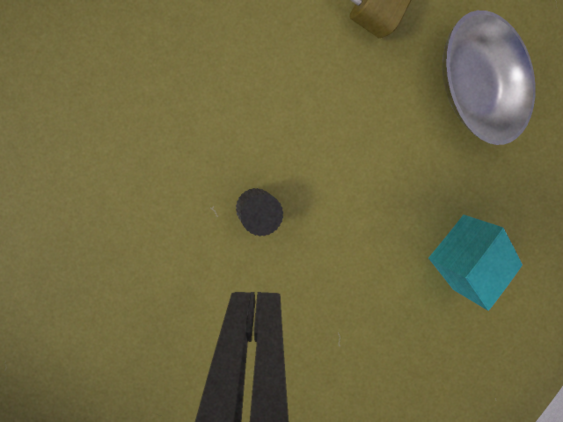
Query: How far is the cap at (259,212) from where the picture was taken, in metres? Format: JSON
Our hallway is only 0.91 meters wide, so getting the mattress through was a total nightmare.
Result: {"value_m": 0.183}
